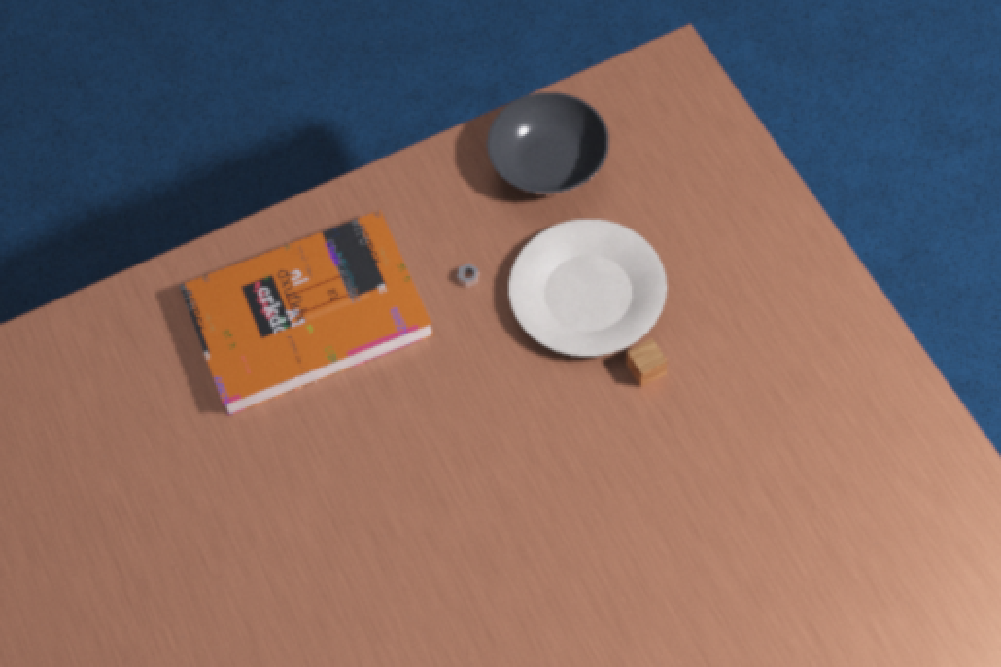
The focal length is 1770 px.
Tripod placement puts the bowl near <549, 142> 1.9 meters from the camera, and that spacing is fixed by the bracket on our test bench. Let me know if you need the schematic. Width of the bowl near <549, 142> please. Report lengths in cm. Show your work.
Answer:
Distance from the camera = 190.0 cm (given)
Edge pixels: (488, 142), (609, 142)
Span in the image = 609 - 488 = 121 px
Real span = distance from the camera × span in the image / focal length = 190.0 × 121 / 1770 = 13.0 cm
